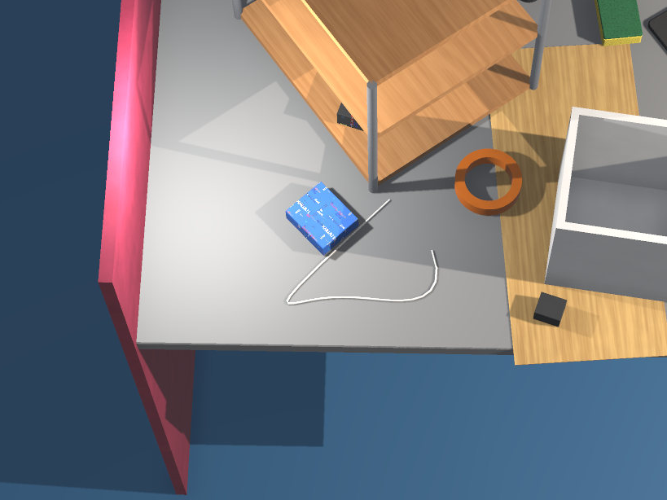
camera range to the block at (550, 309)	293 cm
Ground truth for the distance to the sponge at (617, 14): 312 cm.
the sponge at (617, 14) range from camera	312 cm
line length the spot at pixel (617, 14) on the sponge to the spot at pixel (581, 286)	48 cm
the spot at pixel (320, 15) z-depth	276 cm
